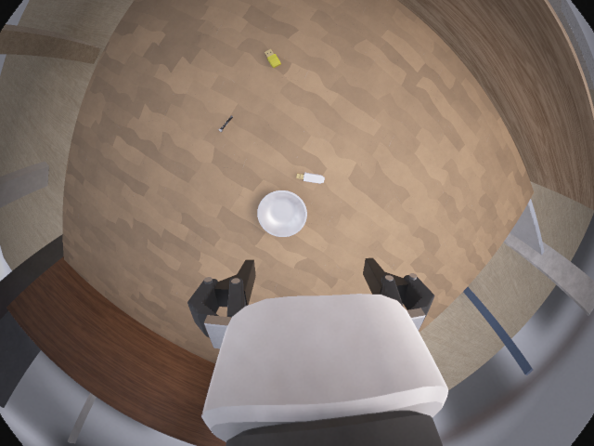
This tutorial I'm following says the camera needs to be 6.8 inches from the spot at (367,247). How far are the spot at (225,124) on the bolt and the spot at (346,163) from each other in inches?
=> roughly 8.4 inches
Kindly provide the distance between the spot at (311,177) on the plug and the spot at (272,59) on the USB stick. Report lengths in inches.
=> roughly 8.3 inches
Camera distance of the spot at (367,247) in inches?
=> roughly 16.6 inches
